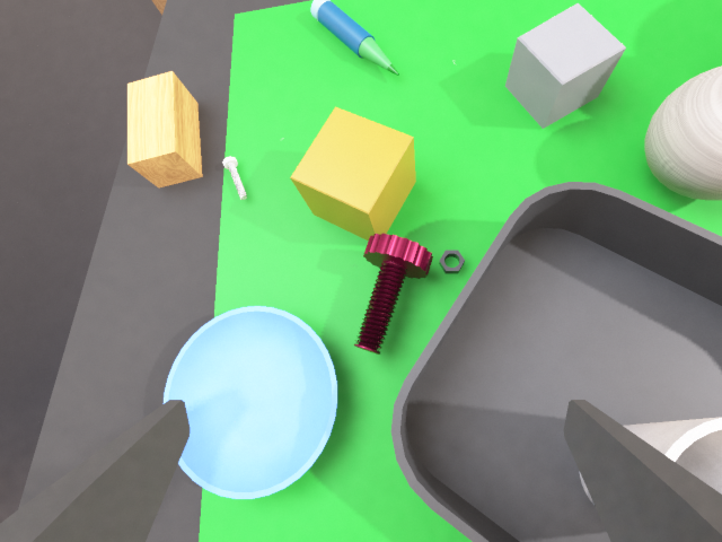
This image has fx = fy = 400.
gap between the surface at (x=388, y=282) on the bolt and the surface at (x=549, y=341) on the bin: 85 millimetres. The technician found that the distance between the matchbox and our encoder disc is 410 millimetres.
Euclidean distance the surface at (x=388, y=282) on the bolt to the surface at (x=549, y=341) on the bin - 85 millimetres
